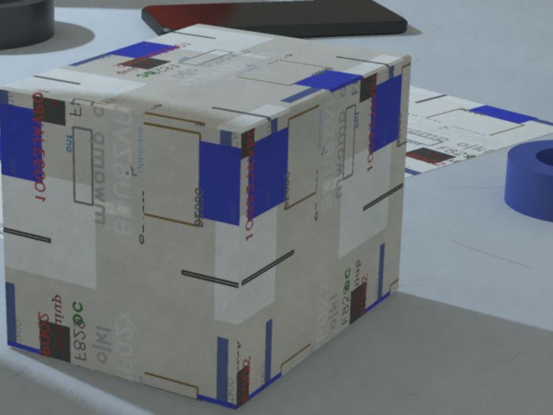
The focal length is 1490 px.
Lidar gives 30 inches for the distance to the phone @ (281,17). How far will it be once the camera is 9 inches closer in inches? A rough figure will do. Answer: 21 inches.
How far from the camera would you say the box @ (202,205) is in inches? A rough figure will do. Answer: 14 inches.
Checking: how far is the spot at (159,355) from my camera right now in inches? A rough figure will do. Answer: 14 inches.
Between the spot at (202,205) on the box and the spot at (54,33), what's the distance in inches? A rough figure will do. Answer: 16 inches.
